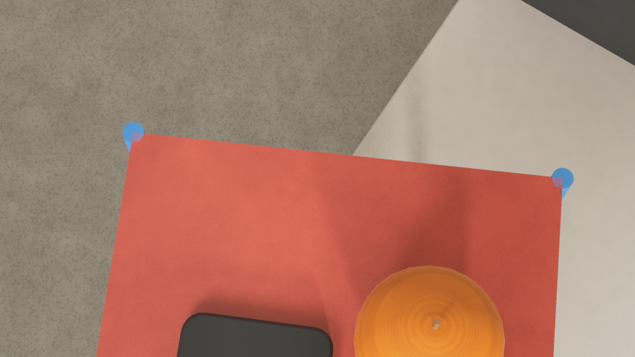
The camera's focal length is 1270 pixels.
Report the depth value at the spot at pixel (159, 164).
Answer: about 613 millimetres
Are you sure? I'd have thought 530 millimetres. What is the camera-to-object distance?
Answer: about 613 millimetres
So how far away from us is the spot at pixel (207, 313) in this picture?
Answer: about 583 millimetres
